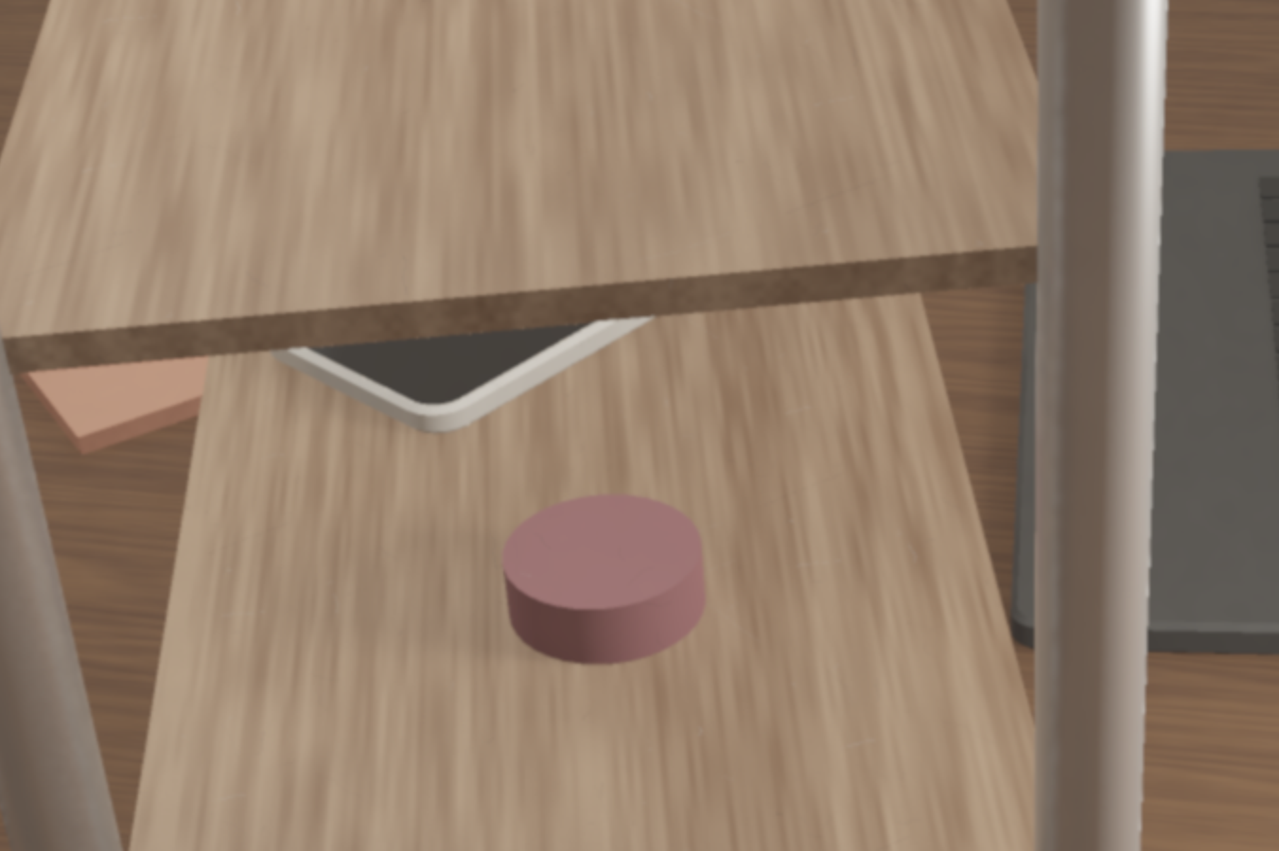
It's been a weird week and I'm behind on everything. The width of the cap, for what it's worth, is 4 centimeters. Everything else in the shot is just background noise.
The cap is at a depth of 57 centimeters.
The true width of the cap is 4 centimeters.
